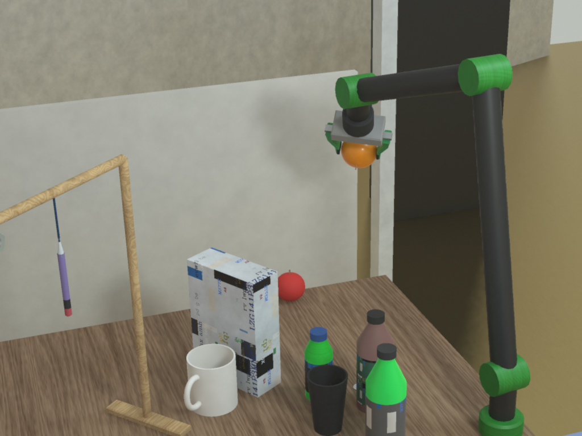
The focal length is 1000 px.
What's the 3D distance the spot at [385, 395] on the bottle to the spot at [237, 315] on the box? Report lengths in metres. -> 0.33
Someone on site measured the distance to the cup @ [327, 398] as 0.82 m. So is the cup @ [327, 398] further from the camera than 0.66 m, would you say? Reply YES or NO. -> YES
